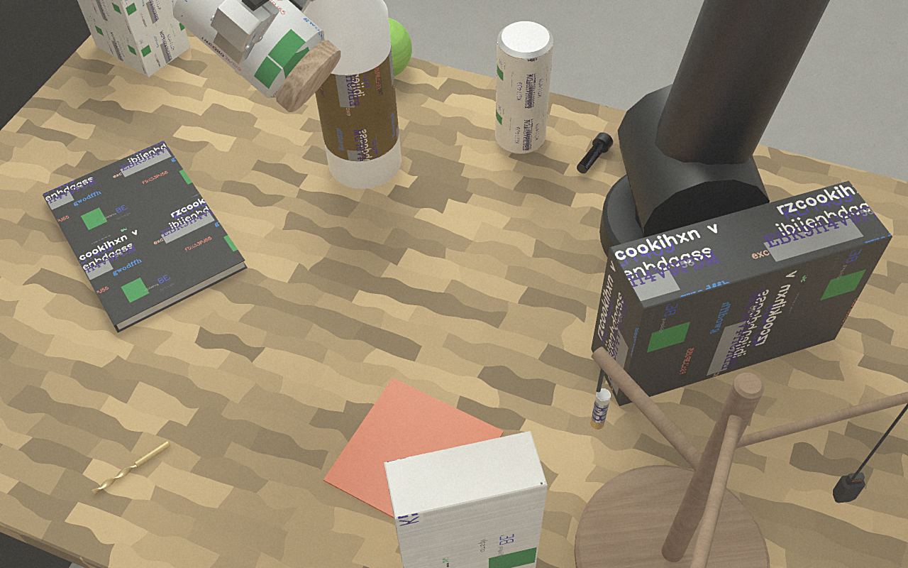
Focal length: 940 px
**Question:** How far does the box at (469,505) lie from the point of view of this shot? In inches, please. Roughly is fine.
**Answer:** 22 inches

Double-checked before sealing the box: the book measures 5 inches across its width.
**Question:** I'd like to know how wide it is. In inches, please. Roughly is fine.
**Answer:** 5 inches

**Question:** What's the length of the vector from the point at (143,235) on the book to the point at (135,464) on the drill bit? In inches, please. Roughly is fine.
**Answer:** 9 inches

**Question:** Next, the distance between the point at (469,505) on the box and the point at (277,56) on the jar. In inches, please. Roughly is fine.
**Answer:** 12 inches

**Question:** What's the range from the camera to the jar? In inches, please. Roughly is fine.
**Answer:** 25 inches

